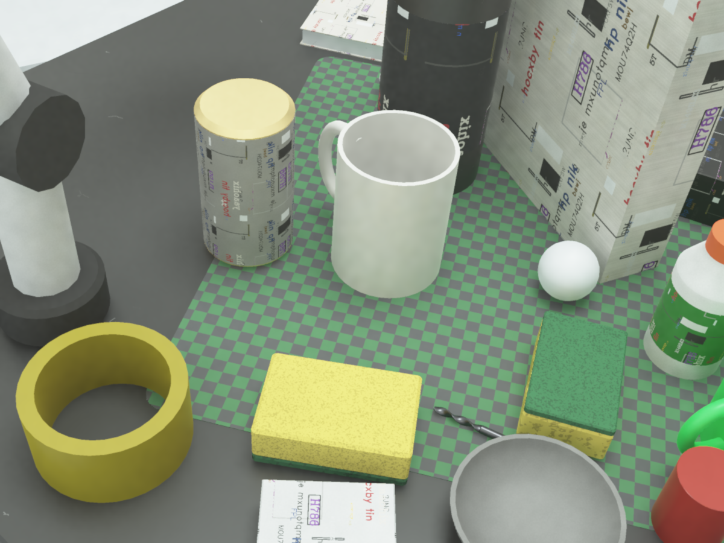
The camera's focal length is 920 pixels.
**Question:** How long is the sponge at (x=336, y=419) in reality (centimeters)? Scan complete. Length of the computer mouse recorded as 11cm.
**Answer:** 9.3

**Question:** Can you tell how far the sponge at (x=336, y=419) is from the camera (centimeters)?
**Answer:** 53.6

